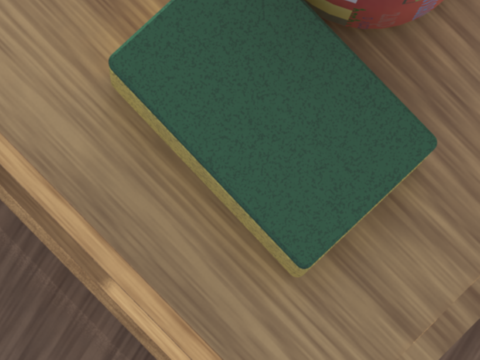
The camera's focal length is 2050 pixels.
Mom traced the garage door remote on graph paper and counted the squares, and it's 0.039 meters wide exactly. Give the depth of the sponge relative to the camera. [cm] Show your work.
Physical span ≈ 9.0 cm
Edge pixels: (169, 1), (369, 211)
Apparent span = sqrt((369 - 169)^2 + (211 - 1)^2) = 290 px
Distance from the camera = focal length * physical span / apparent span = 2050 * 9.0 / 290 = 63.6 cm
